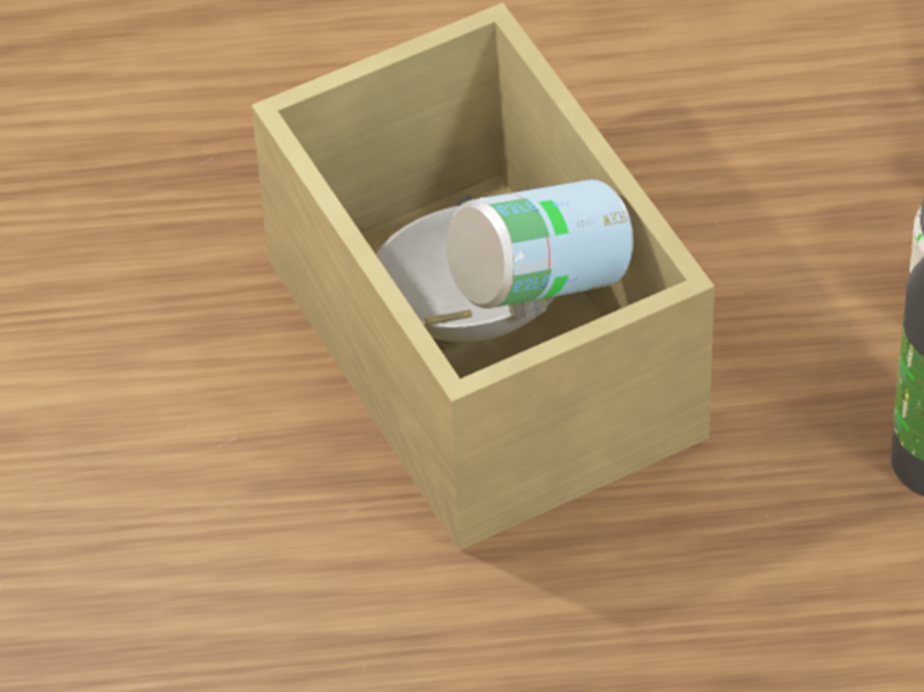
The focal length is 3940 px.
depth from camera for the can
2.63 meters
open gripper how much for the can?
0.07 meters
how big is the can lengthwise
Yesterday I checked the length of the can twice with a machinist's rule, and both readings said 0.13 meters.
0.13 meters
